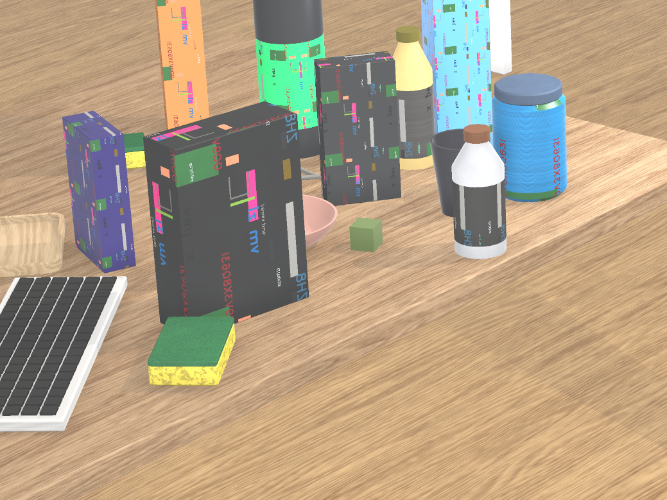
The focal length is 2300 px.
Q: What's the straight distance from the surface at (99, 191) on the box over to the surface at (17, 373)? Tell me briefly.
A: 0.31 m
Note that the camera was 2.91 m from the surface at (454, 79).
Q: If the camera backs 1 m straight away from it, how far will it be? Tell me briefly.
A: That comes to 3.91 m.
